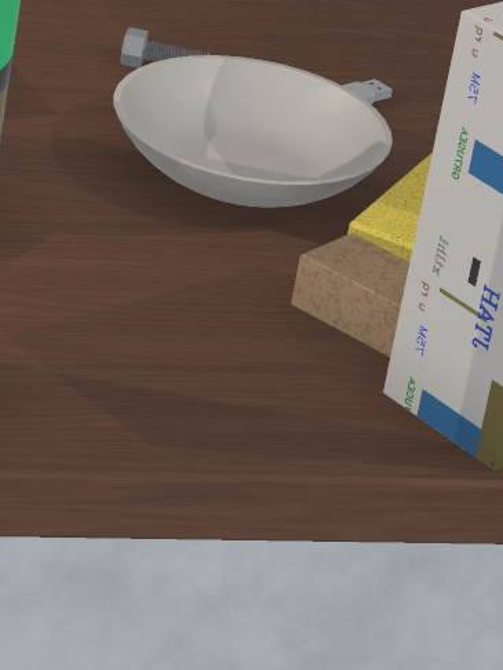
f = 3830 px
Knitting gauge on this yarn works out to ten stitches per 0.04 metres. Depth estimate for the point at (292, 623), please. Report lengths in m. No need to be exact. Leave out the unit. 2.4
